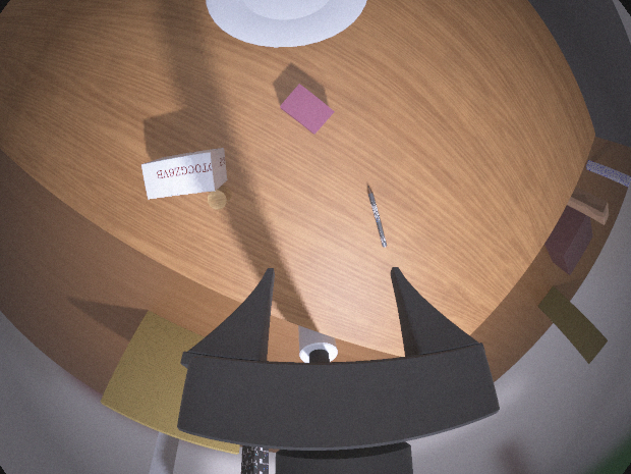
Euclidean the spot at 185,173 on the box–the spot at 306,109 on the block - 180 mm
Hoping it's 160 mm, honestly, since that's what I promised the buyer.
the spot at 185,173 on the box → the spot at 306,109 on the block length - 180 mm
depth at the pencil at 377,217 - 393 mm
